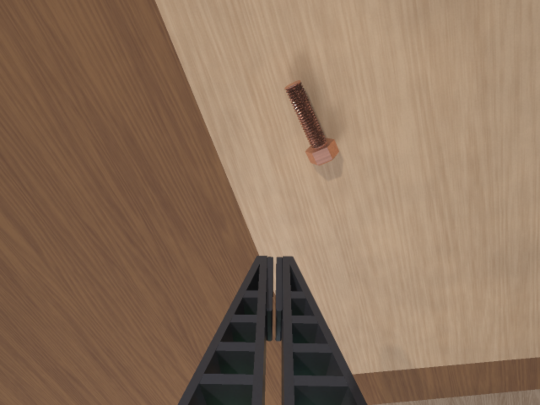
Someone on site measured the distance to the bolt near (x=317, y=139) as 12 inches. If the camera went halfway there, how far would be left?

Going by the figure you gave, it's 6 inches.

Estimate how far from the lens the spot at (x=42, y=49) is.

The spot at (x=42, y=49) has a depth from the camera of 12.3 inches.

